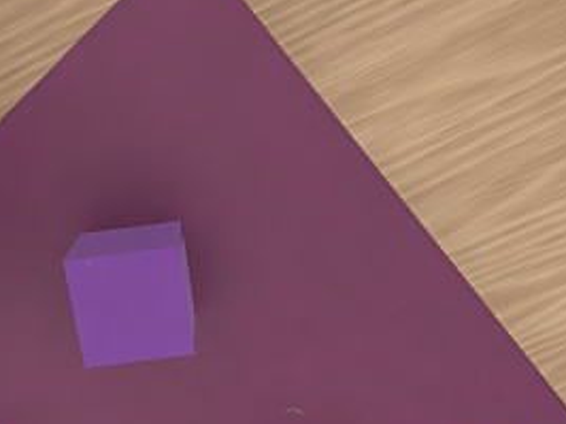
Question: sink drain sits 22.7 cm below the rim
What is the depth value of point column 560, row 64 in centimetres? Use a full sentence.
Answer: Measured from the camera, point column 560, row 64 is 21.6 cm away.

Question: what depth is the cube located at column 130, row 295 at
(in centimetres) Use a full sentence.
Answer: Measured from the camera, the cube located at column 130, row 295 is 17.9 cm away.

